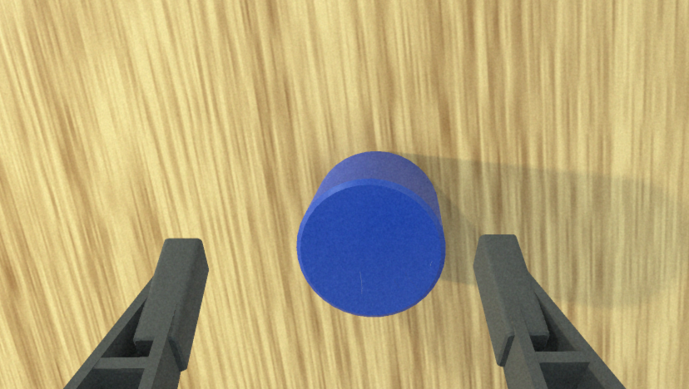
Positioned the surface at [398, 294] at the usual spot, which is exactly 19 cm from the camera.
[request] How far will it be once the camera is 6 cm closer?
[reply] That would be 13 cm.
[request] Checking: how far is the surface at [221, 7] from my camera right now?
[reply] 21 cm.
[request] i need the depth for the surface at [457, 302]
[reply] Depth: 24 cm.
